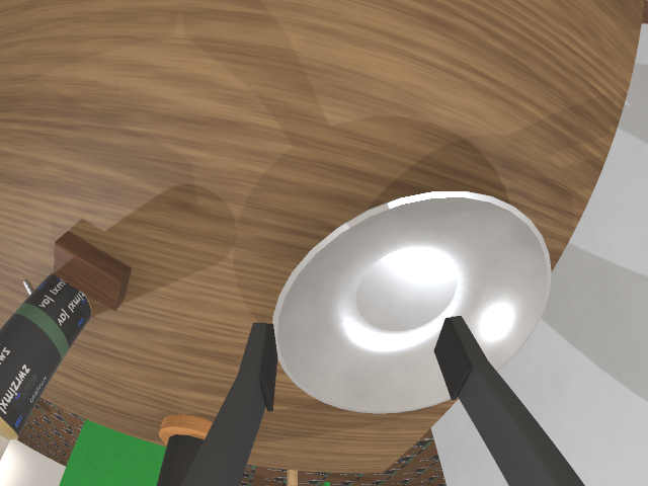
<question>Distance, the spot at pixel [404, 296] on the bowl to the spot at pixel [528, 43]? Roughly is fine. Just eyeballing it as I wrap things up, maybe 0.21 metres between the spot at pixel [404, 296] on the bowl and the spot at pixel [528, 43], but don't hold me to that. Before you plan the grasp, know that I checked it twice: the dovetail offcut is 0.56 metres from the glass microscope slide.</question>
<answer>approximately 0.18 metres</answer>
